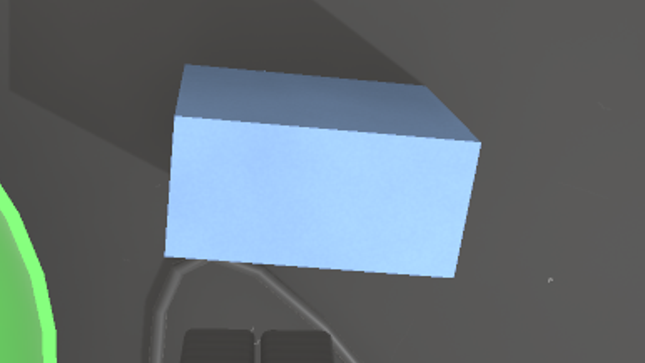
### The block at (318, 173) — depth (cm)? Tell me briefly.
The block at (318, 173) is at a depth of 16.3 centimetres.

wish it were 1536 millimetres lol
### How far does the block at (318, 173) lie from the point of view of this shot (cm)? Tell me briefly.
The camera is separated from the block at (318, 173) by 16.3 centimetres.

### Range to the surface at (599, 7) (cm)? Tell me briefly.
The surface at (599, 7) is at a depth of 20.7 centimetres.

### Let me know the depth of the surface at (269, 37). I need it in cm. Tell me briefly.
The z-distance from the camera to the surface at (269, 37) is 19.9 centimetres.

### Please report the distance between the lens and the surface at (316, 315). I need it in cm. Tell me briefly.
The distance between the lens and the surface at (316, 315) is 22.5 centimetres.

